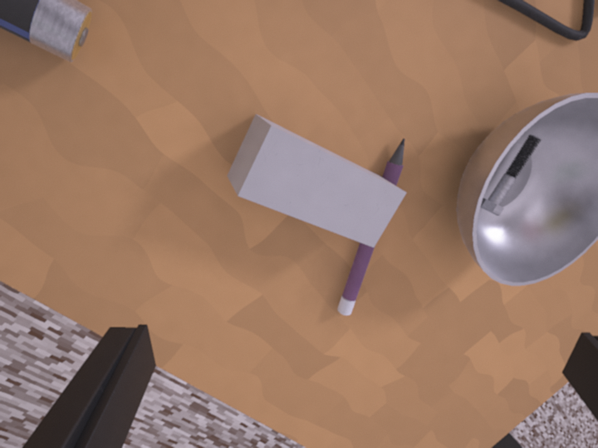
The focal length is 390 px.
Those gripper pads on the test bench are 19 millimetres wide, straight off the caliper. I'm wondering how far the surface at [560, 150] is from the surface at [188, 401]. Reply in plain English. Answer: About 1507 millimetres, straight-line.
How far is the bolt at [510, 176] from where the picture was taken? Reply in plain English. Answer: Somewhere near 298 millimetres.
